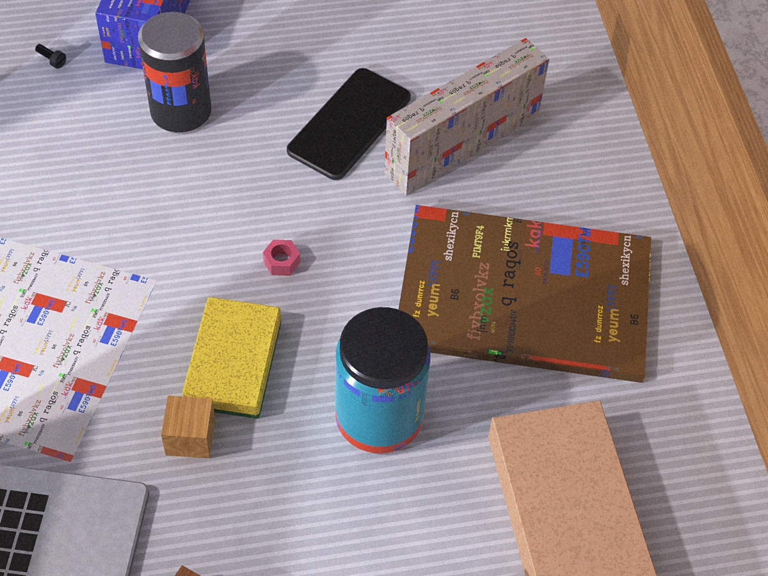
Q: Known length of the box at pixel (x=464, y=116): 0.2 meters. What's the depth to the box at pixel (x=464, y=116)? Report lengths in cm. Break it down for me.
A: Physical size ~ 20.0 cm (from the question)
Endpoints: (384, 163), (548, 64)
Size in pixels = sqrt((548 - 384)**2 + (163 - 64)**2) = 192 px
Focal length ~ 1380 px
Depth = focal length * physical size / size in pixels = 1380 * 20.0 / 192 = 143.8 cm
